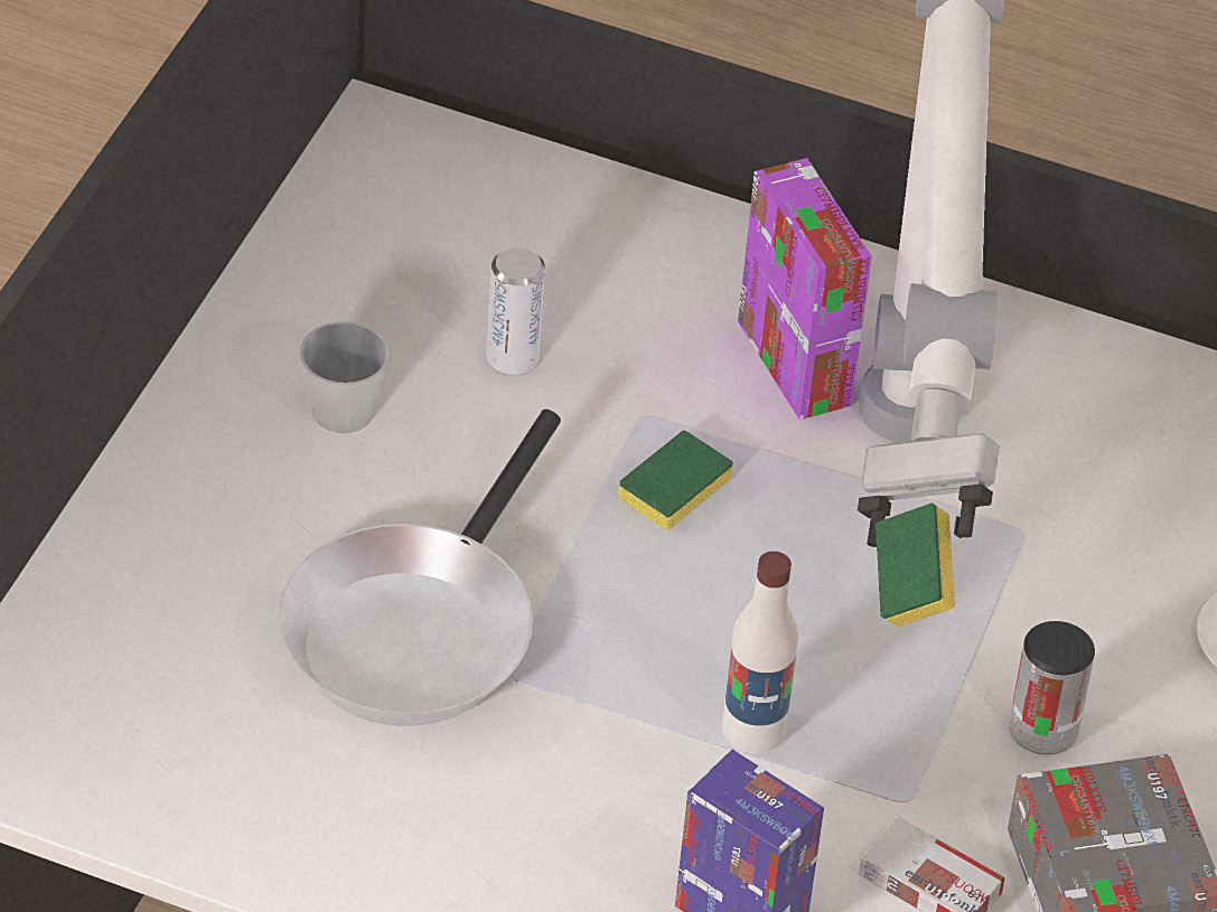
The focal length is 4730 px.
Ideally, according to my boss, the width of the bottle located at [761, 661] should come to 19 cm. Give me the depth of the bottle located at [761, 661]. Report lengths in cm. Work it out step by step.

Physical size ≈ 5.9 cm
Endpoints: (731, 648), (795, 656)
Apparent size = sqrt((795 - 731)^2 + (656 - 648)^2) = 64 px
Depth = focal length * physical size / apparent size = 4730 * 5.9 / 64 = 436.0 cm
